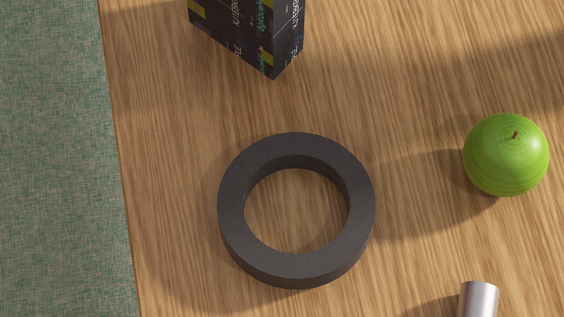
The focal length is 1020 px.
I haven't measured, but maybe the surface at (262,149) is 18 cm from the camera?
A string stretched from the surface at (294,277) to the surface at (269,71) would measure 17 cm.
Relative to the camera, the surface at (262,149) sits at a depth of 74 cm.
